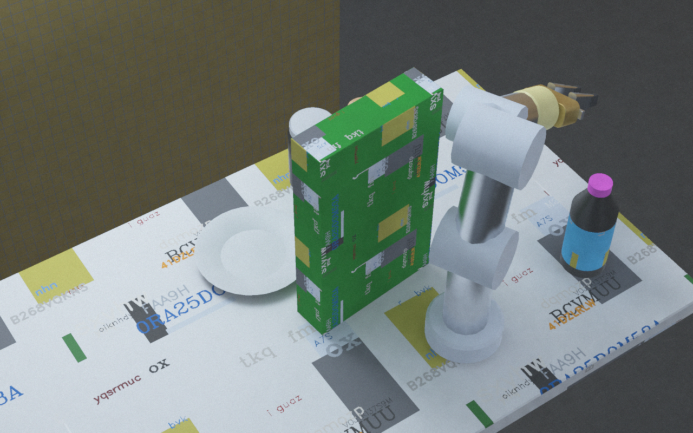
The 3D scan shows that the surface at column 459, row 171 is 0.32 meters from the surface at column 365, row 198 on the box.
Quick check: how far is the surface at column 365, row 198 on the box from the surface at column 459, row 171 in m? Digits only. 0.32
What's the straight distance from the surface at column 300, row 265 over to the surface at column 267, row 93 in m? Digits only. 0.71
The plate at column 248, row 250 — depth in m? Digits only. 1.5
